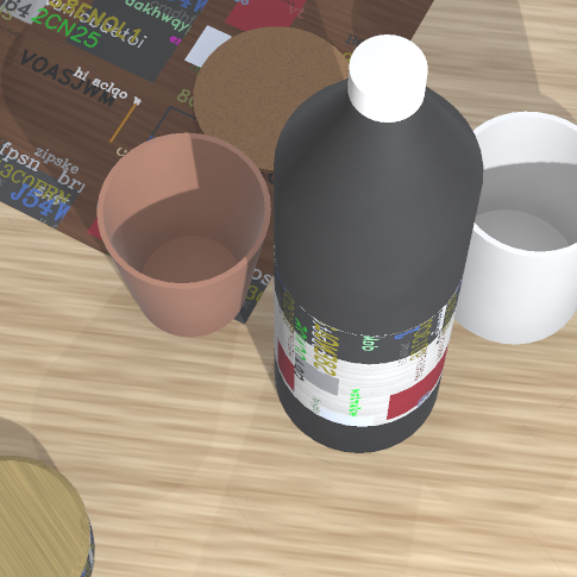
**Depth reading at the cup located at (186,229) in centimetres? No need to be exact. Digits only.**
96

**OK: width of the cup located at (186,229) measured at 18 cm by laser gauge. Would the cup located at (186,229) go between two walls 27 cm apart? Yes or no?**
Yes.

